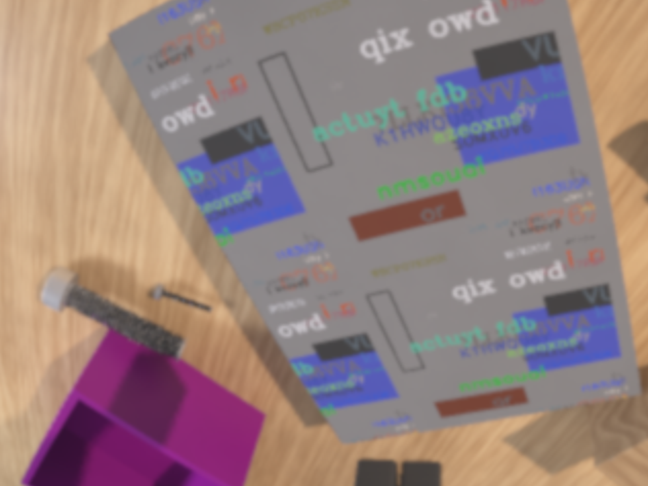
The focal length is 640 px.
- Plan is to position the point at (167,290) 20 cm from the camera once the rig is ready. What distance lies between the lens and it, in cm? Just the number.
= 27.2
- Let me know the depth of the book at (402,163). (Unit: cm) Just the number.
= 19.2
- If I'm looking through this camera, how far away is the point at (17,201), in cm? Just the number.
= 26.2
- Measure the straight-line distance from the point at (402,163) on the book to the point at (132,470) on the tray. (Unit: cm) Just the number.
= 26.3
